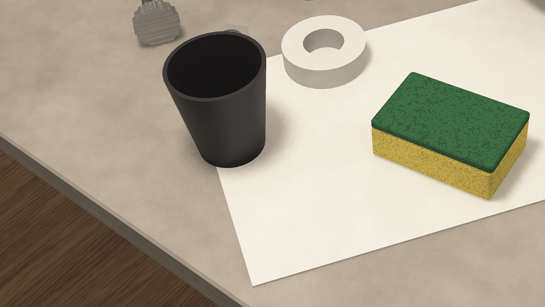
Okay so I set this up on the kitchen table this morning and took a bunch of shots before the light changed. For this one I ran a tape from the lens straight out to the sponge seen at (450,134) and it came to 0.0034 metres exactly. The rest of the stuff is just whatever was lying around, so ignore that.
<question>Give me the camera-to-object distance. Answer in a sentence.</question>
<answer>It looks closer to 0.56 metres, so I'd double-check that 0.0034 metres.</answer>
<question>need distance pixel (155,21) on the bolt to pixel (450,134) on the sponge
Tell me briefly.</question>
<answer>Somewhere around 0.27 metres.</answer>
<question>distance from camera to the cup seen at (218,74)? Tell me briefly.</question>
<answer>Close to 0.61 metres.</answer>
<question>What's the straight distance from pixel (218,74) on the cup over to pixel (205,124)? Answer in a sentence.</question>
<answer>That's roughly 0.06 metres.</answer>
